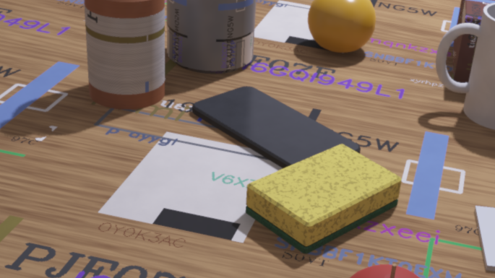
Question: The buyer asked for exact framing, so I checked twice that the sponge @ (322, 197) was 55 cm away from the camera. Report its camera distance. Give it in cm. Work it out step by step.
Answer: Depth = 55.0 cm (given)
Answer: 55.0 cm
